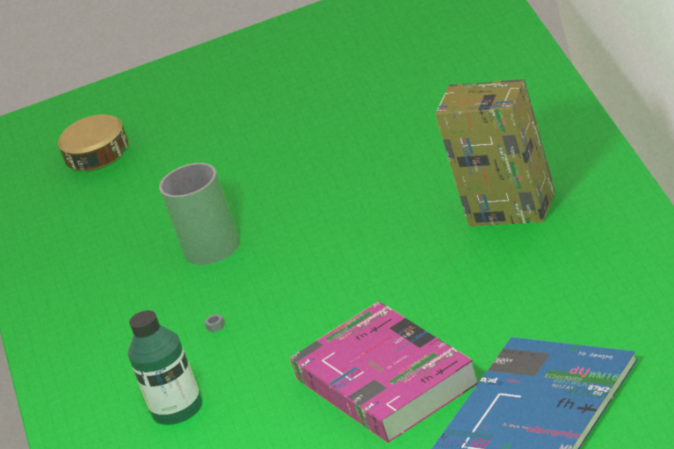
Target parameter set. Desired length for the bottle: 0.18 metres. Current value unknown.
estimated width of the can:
0.08 metres
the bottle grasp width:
0.06 metres
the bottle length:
0.13 metres
